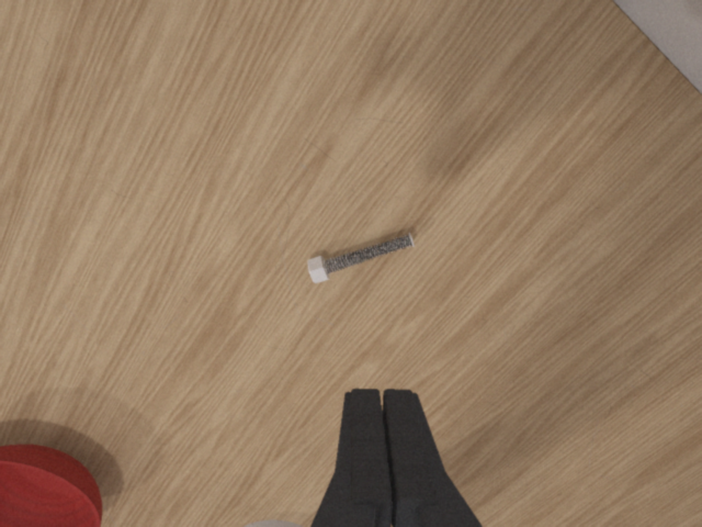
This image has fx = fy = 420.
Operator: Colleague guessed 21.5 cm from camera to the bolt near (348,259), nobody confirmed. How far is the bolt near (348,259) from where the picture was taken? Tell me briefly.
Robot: Maybe 26.7 cm.
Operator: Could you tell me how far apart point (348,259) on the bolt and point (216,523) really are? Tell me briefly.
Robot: 30.9 cm
